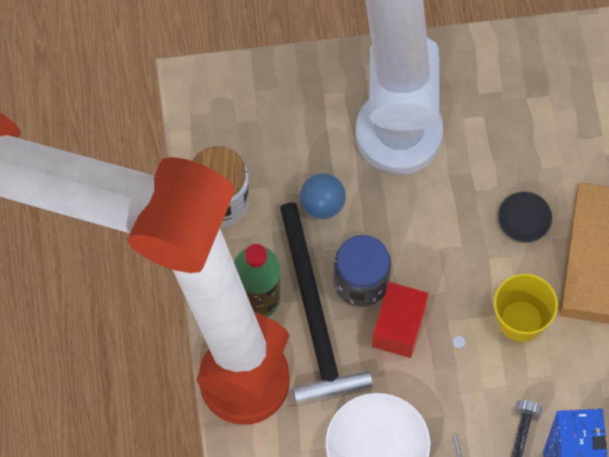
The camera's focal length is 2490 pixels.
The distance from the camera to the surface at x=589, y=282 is 3.55 meters.
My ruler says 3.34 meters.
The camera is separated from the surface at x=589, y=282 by 3.34 meters.
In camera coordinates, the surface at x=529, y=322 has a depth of 3.35 meters.
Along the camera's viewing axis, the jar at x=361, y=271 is 3.29 meters out.
